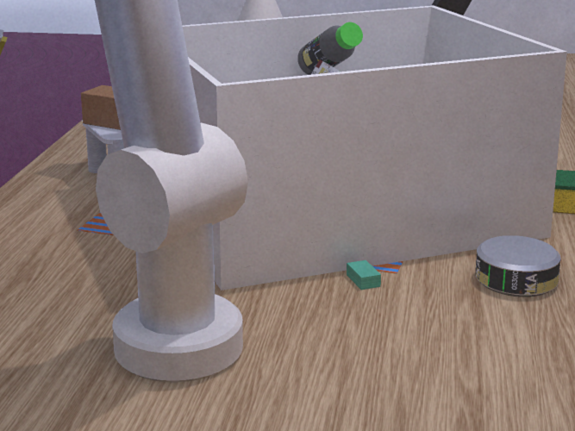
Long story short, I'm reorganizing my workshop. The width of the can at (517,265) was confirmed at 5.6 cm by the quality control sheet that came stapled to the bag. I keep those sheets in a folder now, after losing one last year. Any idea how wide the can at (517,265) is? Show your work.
Physical size = 5.6 cm (your figure)
So the width is 5.6 cm.
